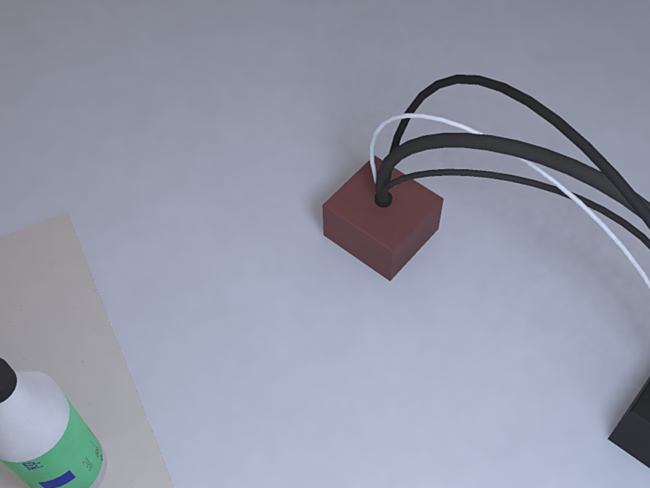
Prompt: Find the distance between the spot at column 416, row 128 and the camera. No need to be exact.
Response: About 91 cm

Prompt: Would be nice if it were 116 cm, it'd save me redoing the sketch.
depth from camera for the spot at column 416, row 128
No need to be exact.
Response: About 91 cm

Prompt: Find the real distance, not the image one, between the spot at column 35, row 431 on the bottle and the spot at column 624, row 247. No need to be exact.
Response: About 45 cm

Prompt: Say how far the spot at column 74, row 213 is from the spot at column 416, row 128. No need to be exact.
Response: About 39 cm

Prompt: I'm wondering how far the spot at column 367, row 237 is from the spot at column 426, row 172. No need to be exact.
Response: About 10 cm

